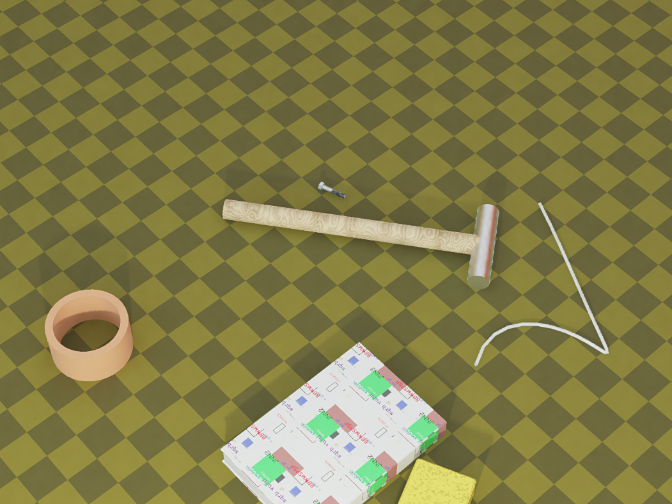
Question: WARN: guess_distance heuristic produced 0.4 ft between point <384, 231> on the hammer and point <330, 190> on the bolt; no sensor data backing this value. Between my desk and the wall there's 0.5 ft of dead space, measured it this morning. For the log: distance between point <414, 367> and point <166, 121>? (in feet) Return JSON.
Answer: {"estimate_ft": 1.6}

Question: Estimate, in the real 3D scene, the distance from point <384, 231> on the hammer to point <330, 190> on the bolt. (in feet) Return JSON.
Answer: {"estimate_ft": 0.3}

